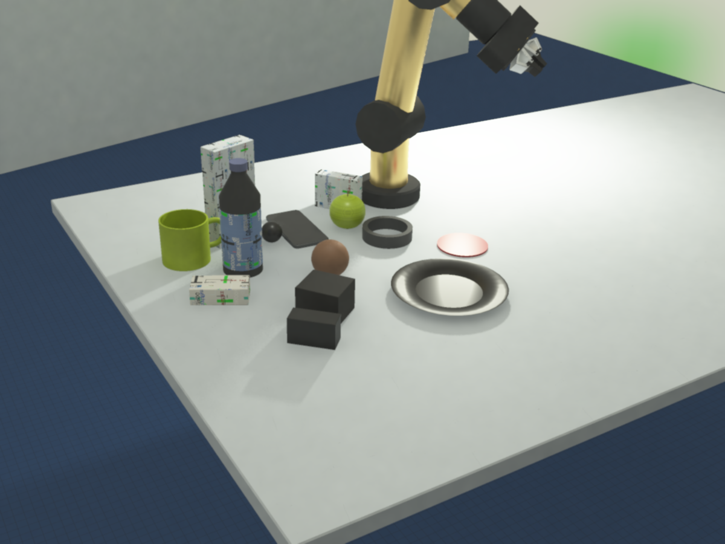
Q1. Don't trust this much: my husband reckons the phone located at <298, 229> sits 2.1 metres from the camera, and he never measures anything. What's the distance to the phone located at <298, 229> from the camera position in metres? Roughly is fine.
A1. 1.7 metres

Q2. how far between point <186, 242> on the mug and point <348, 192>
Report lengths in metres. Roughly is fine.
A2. 0.4 metres

